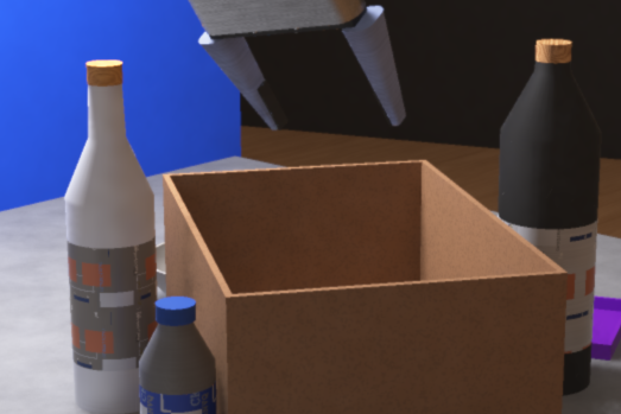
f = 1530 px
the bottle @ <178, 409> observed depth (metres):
1.13
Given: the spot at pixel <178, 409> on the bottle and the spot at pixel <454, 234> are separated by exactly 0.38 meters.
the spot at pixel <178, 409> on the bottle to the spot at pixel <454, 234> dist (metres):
0.38
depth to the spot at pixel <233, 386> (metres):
1.11
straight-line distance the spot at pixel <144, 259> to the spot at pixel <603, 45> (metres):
3.65
